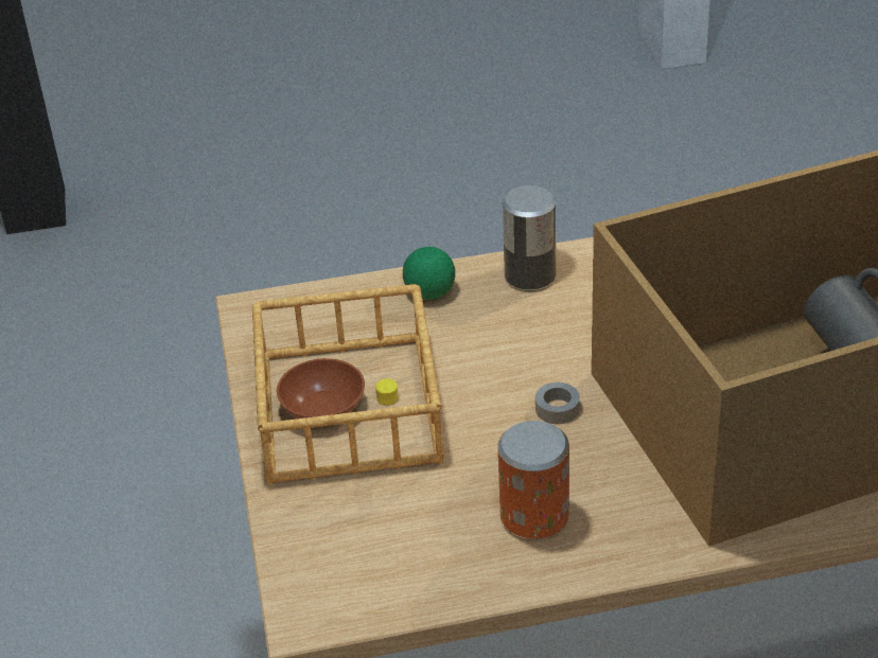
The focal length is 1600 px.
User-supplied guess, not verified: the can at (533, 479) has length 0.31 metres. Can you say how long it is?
~0.13 metres
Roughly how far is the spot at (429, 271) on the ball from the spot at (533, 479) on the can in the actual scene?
~0.42 metres
